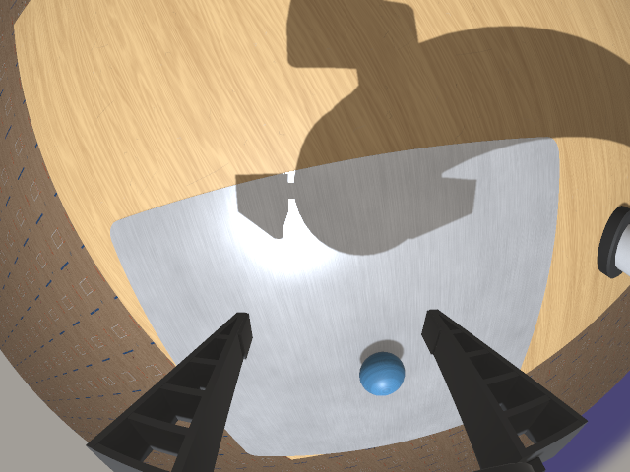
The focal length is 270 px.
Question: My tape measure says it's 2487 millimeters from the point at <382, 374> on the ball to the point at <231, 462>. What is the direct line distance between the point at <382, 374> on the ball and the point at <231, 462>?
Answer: The stated value is 2487 millimeters.

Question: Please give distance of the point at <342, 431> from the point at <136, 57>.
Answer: I get 432 millimeters.

